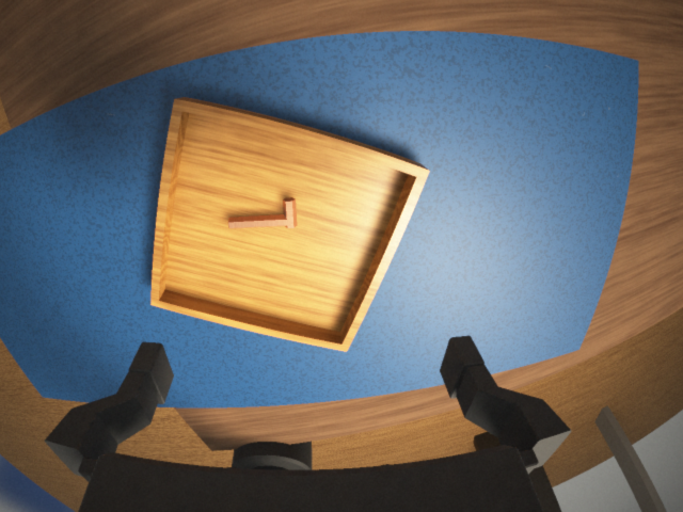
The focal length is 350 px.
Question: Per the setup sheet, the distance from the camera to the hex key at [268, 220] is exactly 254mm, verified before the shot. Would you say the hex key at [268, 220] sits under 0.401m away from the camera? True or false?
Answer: True.

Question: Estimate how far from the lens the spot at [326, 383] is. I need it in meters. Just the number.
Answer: 0.364

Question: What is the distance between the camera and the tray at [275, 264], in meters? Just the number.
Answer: 0.282

